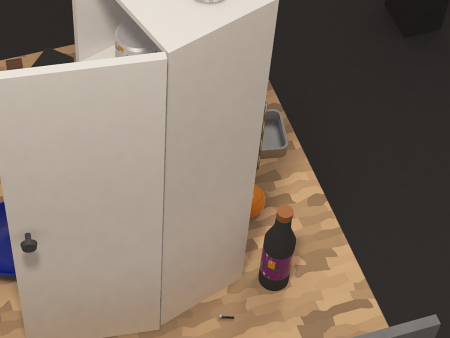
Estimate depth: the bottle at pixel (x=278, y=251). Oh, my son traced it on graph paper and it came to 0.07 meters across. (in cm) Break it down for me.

Actual size = 7.0 cm (as stated)
Edges: (263, 244), (294, 250)
Size in the image = √((294 − 263)² + (250 − 244)²) = 32 px
Focal length ≈ 1160 px
Depth = focal length × actual size / size in the image = 1160 × 7.0 / 32 = 253.8 cm
